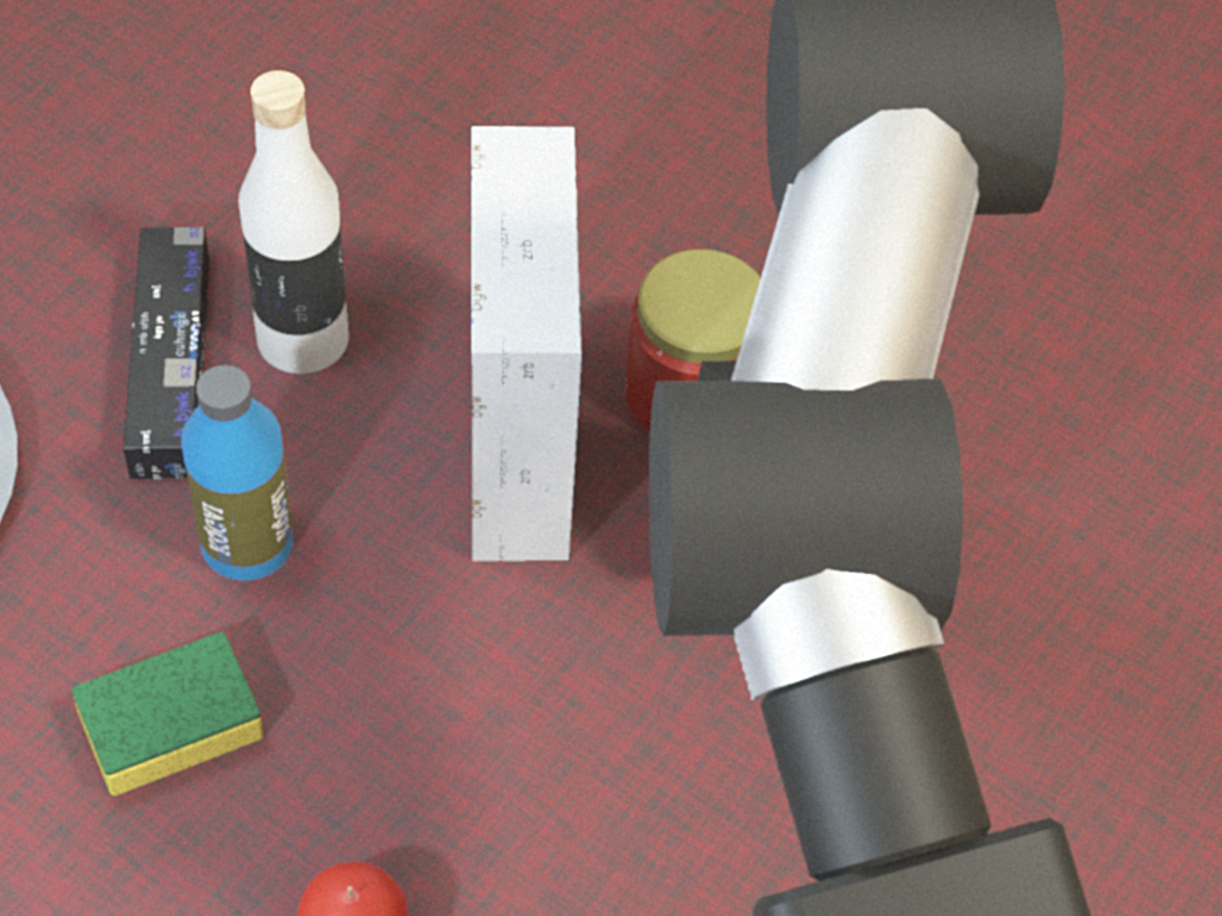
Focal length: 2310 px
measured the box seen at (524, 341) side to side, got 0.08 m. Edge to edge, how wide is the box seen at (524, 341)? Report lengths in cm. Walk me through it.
Real span = 8.0 cm, as given
Answer: 8.0 cm
